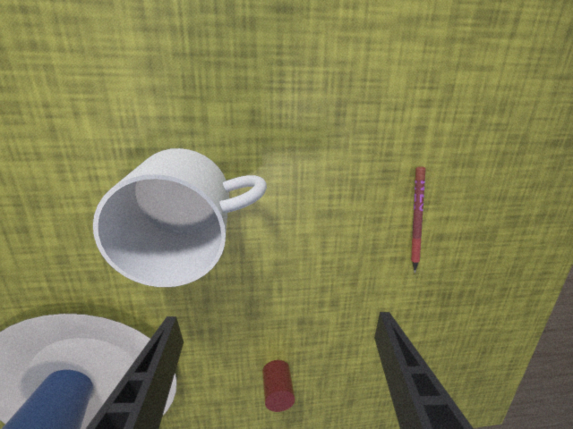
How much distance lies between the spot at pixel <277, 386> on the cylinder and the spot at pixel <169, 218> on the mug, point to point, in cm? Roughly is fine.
23 cm

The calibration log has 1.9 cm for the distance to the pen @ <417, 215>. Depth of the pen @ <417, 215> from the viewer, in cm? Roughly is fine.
It looks closer to 33 cm, so I'd double-check that 1.9 cm.

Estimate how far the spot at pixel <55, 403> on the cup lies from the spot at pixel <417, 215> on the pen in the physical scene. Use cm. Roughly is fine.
42 cm

